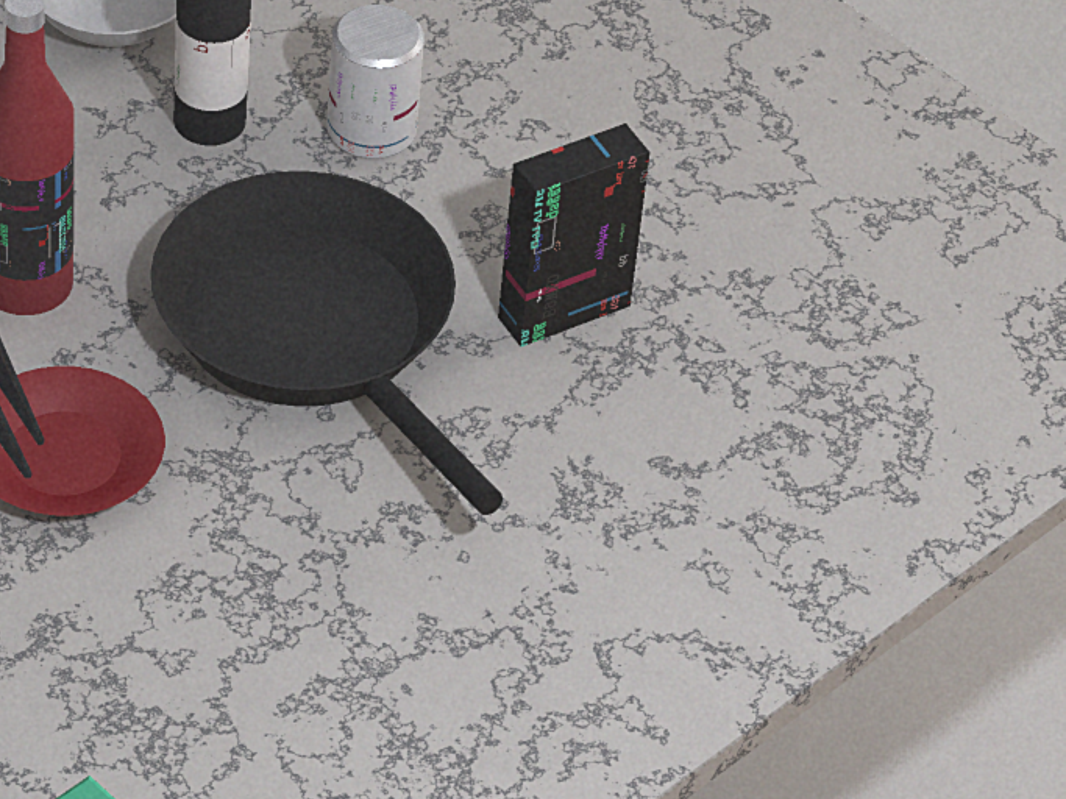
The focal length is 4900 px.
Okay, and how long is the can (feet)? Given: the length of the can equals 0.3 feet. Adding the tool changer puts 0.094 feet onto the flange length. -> 0.3 feet end to end.
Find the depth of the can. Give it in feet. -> 9.5 feet from the camera.
